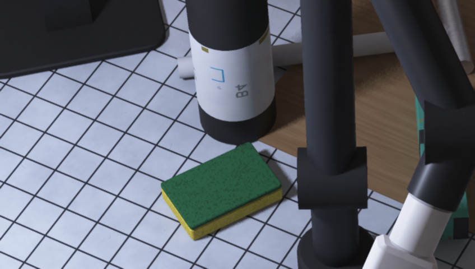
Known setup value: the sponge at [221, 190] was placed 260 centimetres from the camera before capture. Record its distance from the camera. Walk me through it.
Distance from the camera ~ 260.0 cm (your figure)
So the depth is 260.0 cm.
